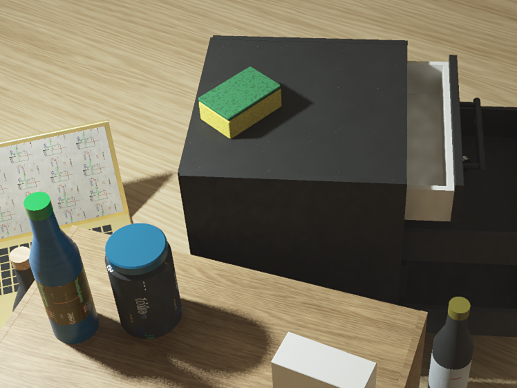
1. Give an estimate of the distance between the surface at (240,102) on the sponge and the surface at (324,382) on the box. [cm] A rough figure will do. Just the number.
42
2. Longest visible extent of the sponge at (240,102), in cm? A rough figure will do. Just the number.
11
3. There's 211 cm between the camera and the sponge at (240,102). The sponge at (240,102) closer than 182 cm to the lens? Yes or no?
no
